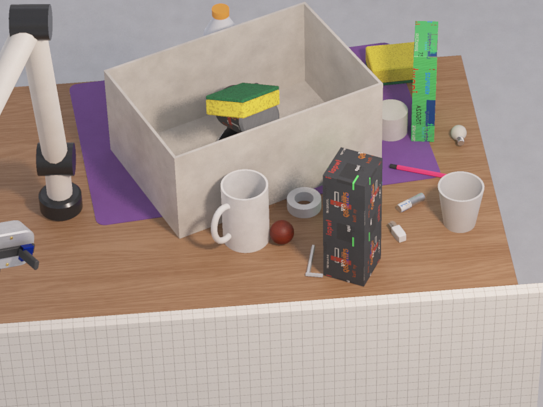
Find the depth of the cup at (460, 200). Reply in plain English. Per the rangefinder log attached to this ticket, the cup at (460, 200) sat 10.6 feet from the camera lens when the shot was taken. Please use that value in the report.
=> The depth is 10.6 feet.
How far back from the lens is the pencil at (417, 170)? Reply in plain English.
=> The depth is 10.8 feet.
